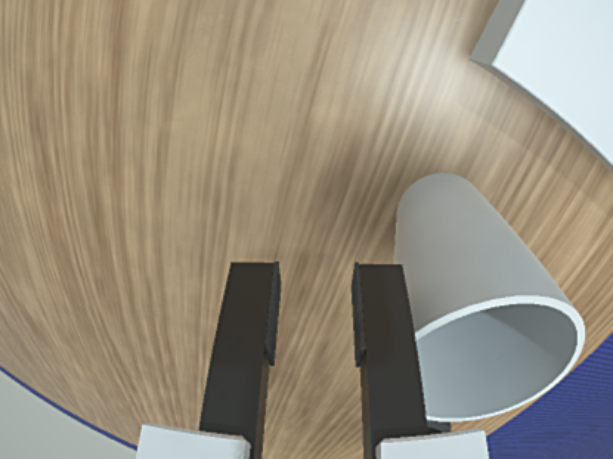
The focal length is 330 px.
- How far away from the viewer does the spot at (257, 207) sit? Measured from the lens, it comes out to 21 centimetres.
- 21 centimetres
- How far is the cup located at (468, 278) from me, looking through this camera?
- 9 centimetres
